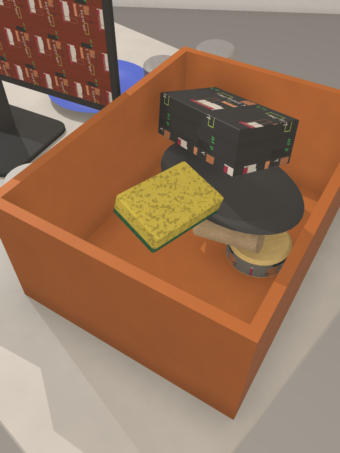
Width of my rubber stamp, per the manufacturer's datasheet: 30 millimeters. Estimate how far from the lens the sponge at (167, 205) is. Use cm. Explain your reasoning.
True size ≈ 7.4 cm
Edge pixels: (151, 177), (186, 232)
Size in the image = √((186 - 151)² + (232 - 177)²) = 65 px
Focal length ≈ 430 px
Depth = focal length · true size / size in the image = 430 · 7.4 / 65 = 49.0 cm
